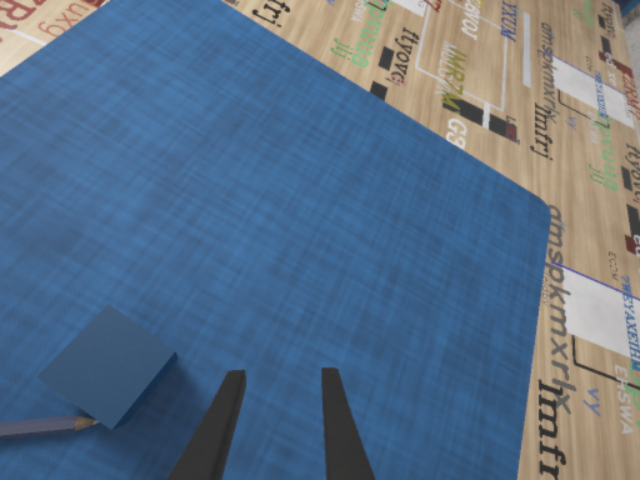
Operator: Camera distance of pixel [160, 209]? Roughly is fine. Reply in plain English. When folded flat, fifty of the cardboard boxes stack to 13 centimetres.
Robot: The distance from the camera to pixel [160, 209] is 24 centimetres.
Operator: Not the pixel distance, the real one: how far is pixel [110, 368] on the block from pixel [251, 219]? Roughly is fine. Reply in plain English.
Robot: A string stretched from pixel [110, 368] on the block to pixel [251, 219] would measure 13 centimetres.
